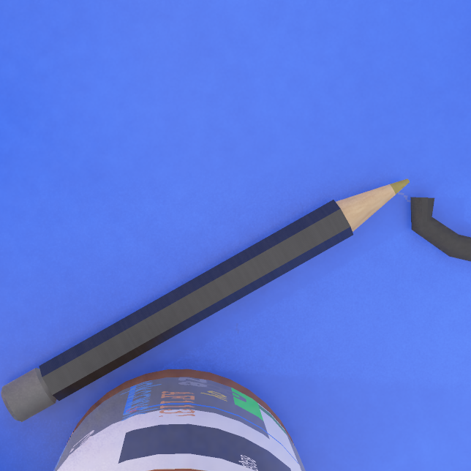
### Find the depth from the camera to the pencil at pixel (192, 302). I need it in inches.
13 in

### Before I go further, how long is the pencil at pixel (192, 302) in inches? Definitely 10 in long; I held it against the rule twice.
10 in

